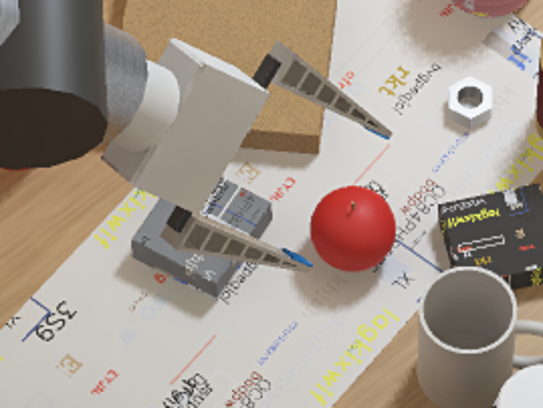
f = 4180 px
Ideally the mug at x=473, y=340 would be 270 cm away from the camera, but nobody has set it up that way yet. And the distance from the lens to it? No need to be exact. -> 308 cm
